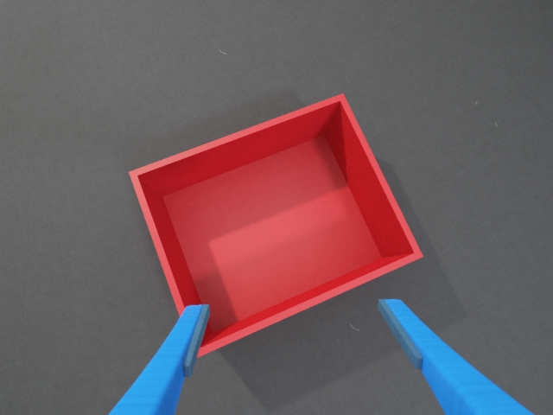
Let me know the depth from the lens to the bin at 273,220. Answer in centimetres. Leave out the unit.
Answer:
40.5
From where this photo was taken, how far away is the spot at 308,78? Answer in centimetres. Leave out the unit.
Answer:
44.8
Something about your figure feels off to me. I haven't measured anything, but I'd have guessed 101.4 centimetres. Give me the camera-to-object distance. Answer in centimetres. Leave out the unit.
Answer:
44.8
